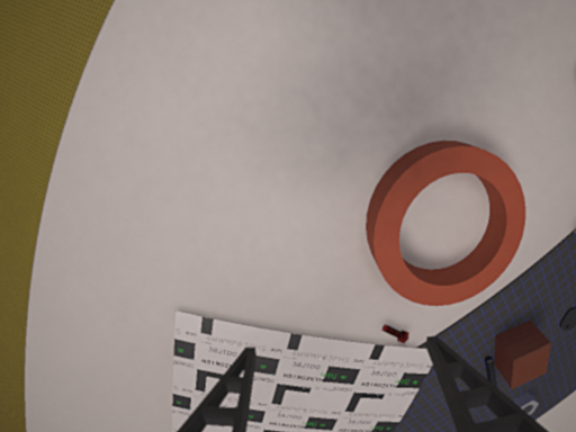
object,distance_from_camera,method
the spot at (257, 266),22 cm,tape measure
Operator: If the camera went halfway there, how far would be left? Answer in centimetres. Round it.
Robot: 11 cm.
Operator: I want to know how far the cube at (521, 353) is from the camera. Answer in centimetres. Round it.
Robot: 21 cm.
